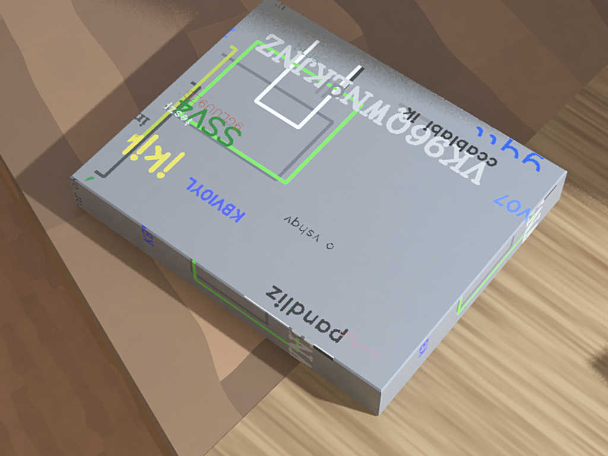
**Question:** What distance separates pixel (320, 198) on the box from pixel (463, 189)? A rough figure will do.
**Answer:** 7 centimeters

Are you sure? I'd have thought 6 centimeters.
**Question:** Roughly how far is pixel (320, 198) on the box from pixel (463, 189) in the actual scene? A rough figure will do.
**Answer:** 7 centimeters

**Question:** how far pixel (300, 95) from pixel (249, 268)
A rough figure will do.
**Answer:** 10 centimeters

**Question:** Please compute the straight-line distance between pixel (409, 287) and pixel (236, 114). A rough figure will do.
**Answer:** 13 centimeters

